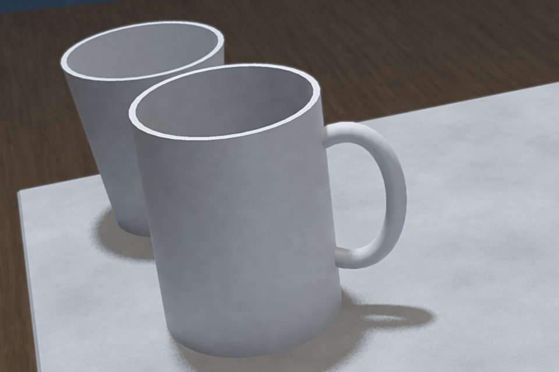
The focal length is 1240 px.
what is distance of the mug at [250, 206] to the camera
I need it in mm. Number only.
556

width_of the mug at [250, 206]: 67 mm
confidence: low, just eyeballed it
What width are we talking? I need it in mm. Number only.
123

